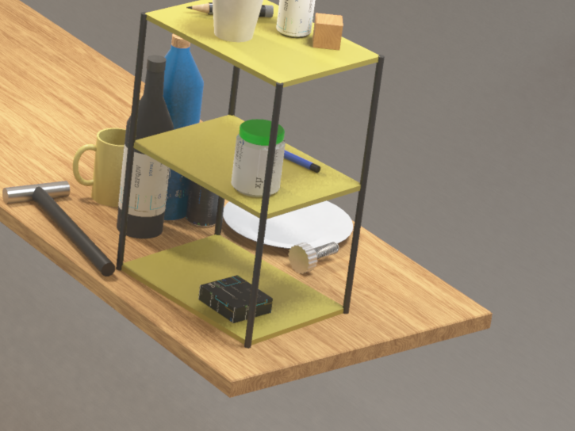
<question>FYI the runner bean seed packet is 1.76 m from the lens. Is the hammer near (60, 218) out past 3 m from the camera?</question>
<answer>Yes.</answer>
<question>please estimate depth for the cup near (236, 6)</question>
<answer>4.24 m.</answer>
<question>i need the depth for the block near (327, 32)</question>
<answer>4.28 m.</answer>
